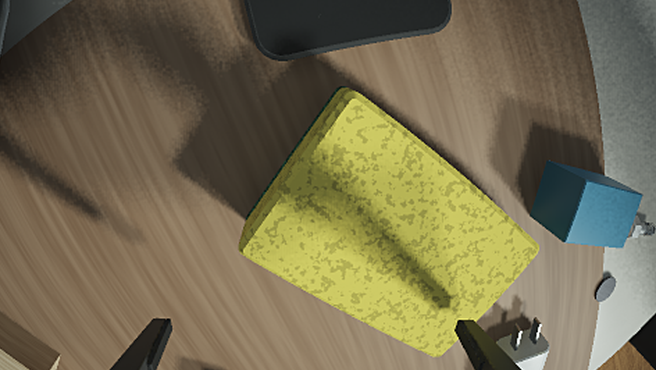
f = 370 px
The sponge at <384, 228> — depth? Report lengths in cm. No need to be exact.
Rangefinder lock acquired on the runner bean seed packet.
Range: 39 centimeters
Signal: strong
~12 centimeters.
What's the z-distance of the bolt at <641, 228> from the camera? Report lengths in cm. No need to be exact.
~16 centimeters.
